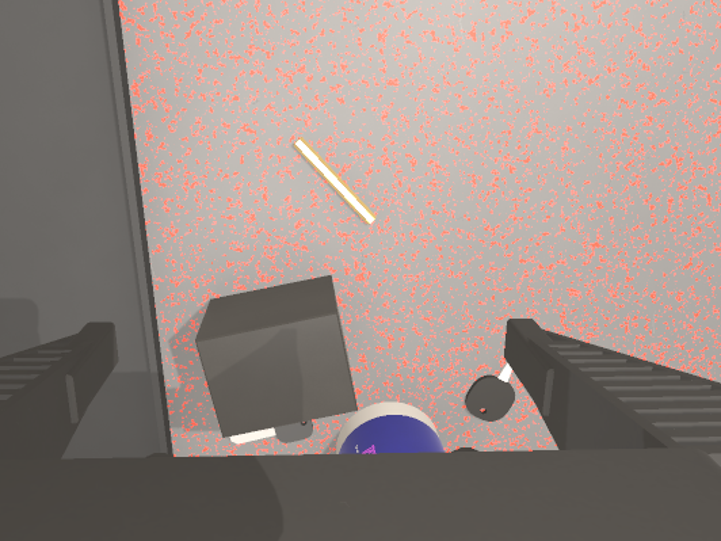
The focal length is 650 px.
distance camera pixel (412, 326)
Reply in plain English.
Pixel (412, 326) is at a depth of 36.3 cm.
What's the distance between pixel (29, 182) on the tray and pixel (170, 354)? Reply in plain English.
In the real scene, pixel (29, 182) on the tray and pixel (170, 354) are separated by 11.4 cm, point to point.
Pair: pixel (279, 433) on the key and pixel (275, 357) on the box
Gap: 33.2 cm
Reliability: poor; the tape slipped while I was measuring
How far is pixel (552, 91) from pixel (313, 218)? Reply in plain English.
The 3D distance between pixel (552, 91) and pixel (313, 218) comes to 13.7 cm.
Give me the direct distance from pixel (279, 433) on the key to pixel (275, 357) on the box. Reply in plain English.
The 3D distance between pixel (279, 433) on the key and pixel (275, 357) on the box comes to 9 cm.
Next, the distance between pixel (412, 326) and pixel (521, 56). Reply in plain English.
The direct distance between pixel (412, 326) and pixel (521, 56) works out to 15.1 cm.
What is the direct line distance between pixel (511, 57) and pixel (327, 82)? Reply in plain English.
The segment joining pixel (511, 57) and pixel (327, 82) has a length of 9.2 cm.
